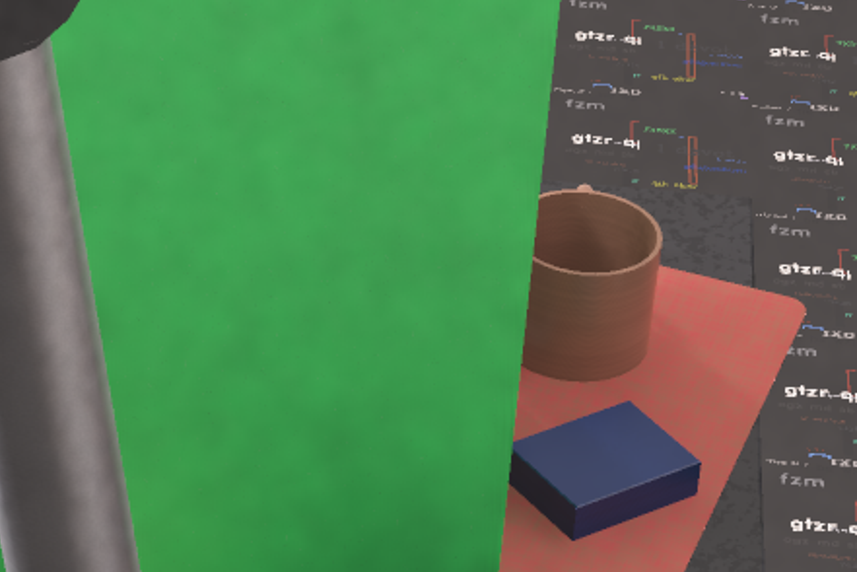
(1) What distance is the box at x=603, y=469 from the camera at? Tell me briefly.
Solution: Looks like 7.5ft.
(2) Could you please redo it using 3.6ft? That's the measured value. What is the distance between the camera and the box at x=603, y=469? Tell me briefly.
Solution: 3.6ft from the camera.
